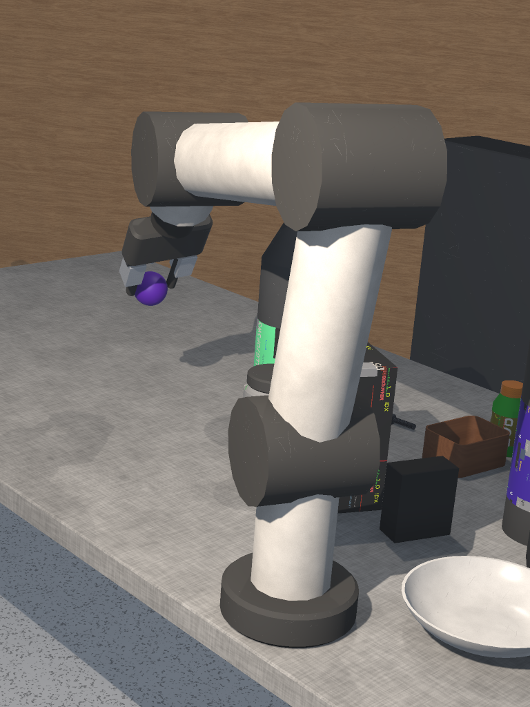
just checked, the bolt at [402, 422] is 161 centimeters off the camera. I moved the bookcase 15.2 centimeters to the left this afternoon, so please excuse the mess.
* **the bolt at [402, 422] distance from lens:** 161 centimeters.
